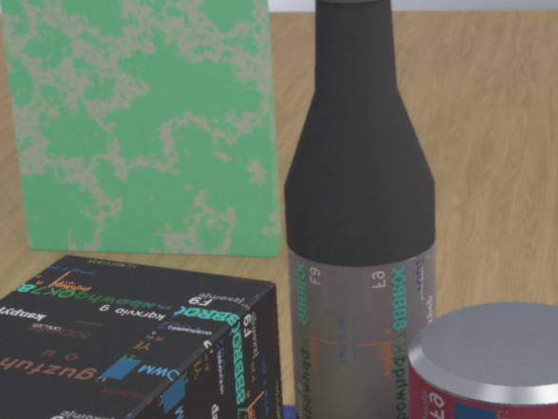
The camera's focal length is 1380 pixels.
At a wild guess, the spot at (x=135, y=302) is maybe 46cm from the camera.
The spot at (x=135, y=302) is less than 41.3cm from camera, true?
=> yes
